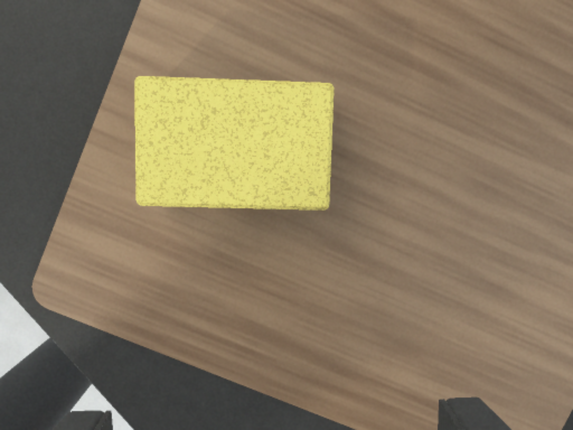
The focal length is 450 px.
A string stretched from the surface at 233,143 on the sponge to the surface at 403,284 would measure 14 centimeters.
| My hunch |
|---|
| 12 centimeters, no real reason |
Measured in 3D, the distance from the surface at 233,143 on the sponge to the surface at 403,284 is 14 centimeters.
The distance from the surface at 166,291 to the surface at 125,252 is 3 centimeters.
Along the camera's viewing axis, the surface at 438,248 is 28 centimeters out.
